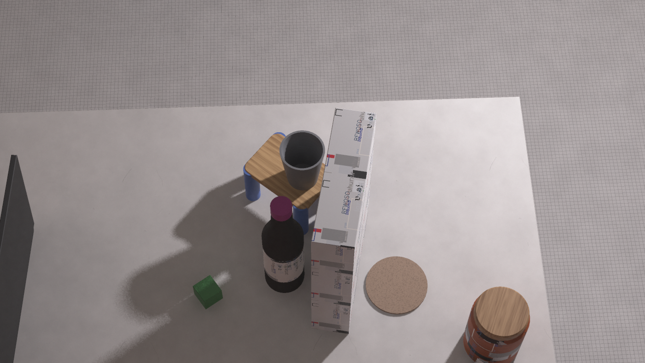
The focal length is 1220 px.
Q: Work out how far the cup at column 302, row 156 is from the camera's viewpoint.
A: 1.82 m.
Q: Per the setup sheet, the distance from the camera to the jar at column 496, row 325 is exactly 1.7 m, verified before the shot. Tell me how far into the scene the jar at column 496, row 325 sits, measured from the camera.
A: 1.7 m.
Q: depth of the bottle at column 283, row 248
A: 1.72 m.
